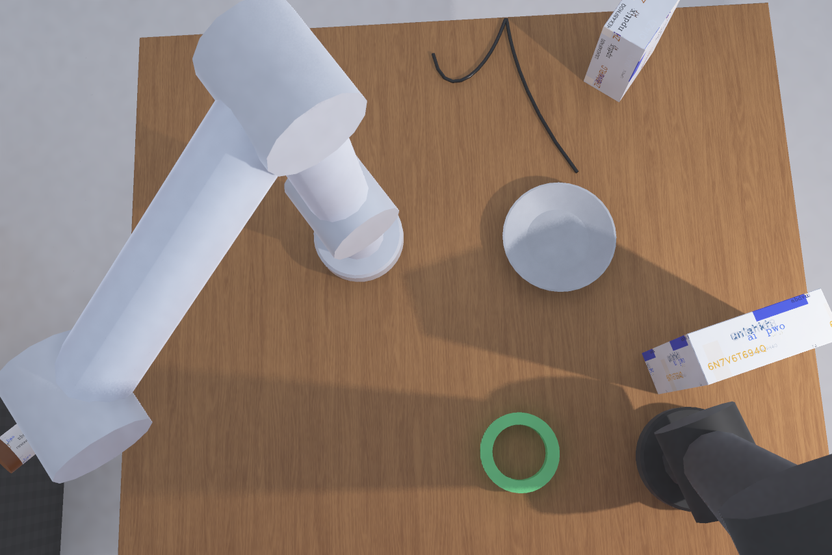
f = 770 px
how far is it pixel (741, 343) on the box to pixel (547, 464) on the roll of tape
0.318 m
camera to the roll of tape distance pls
1.064 m
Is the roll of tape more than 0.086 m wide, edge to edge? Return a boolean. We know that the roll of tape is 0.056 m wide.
False
